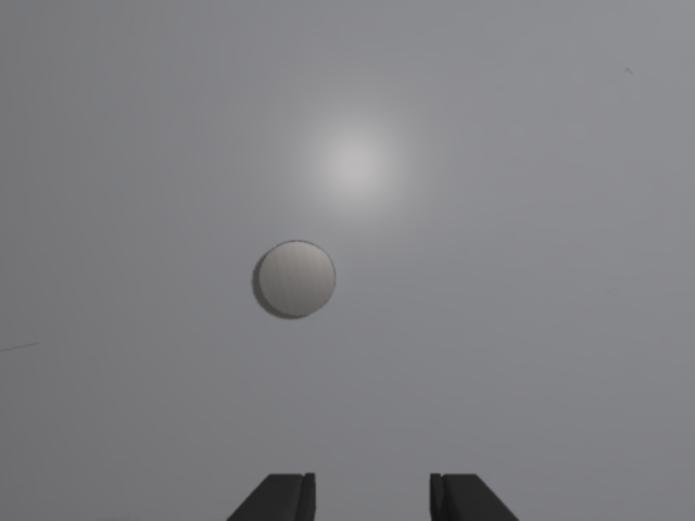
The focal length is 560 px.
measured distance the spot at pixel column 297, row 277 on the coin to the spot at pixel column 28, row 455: 9.1 cm.
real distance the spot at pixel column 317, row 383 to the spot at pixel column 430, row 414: 3.2 cm.
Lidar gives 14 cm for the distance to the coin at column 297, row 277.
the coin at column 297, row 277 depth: 14 cm.
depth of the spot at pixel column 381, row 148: 13.5 cm.
